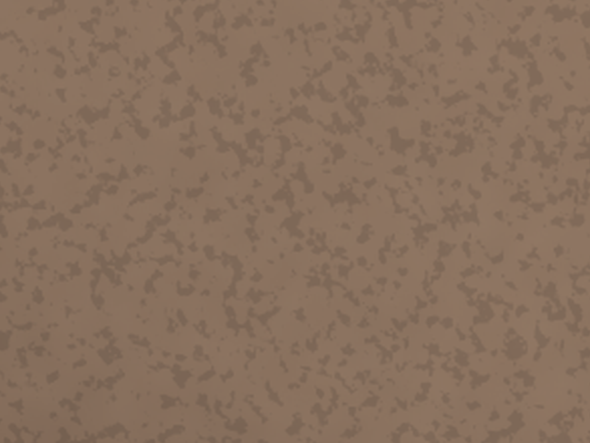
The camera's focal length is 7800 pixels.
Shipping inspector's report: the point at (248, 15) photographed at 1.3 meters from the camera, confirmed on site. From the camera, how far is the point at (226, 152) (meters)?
1.31 meters
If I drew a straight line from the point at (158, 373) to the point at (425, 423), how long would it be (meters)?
0.05 meters
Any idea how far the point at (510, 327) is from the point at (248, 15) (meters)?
0.07 meters
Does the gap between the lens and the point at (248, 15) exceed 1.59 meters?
no
